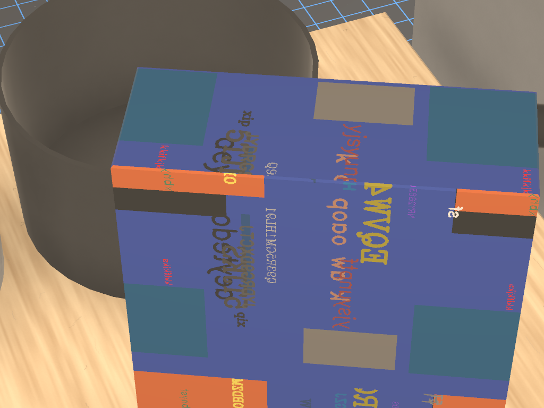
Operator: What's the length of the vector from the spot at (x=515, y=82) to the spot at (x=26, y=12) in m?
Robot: I'd say 1.271 m.
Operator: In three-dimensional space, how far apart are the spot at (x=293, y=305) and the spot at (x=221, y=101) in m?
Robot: Close to 0.087 m.
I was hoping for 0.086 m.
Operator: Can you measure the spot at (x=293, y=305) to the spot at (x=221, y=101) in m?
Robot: The distance is about 0.087 m.
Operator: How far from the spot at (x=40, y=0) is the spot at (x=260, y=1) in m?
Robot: It comes to 1.285 m.
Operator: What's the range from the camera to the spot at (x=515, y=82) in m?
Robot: About 0.894 m from the camera.
